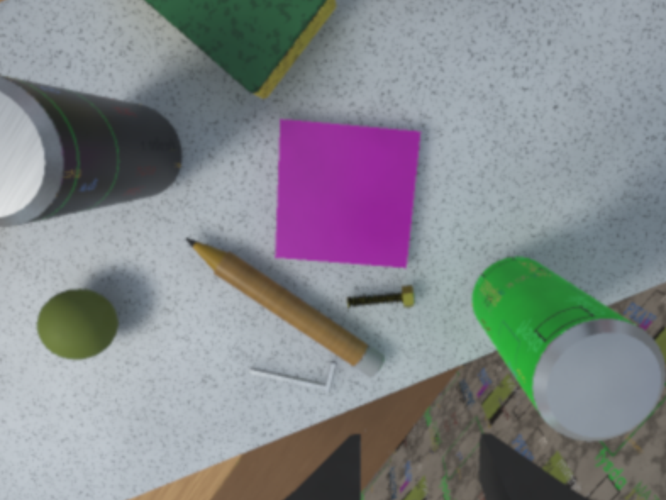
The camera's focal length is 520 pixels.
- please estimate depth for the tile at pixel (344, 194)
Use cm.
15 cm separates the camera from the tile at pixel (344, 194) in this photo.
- 15 cm.
